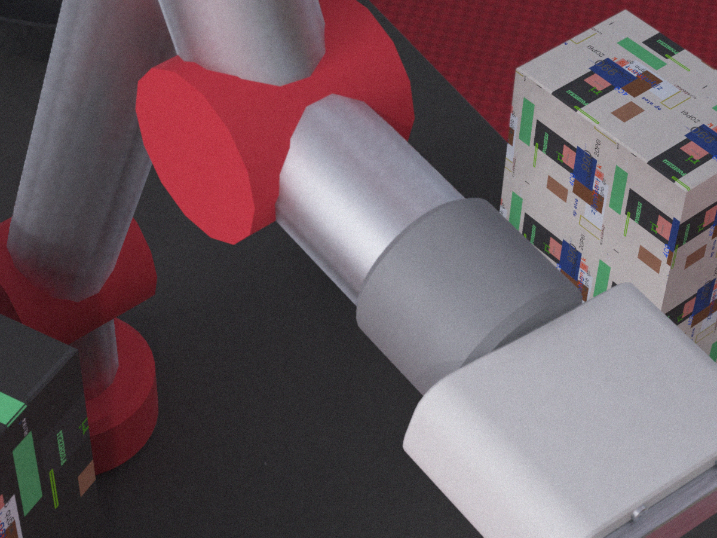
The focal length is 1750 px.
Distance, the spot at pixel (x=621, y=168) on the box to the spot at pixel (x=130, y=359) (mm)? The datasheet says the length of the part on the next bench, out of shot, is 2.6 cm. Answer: 234 mm
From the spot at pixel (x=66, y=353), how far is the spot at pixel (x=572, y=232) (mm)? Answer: 271 mm
